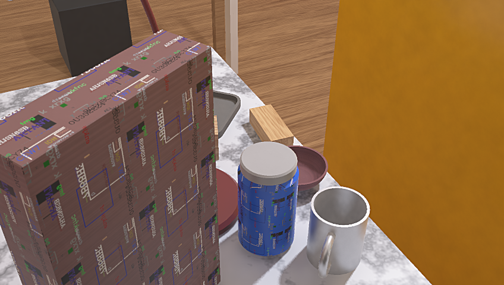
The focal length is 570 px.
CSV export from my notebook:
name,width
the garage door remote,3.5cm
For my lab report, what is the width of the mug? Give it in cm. Approx. 6.5cm
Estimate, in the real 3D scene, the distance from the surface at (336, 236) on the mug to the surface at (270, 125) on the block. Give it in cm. Approx. 28.4cm
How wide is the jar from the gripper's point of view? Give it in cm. Approx. 7cm
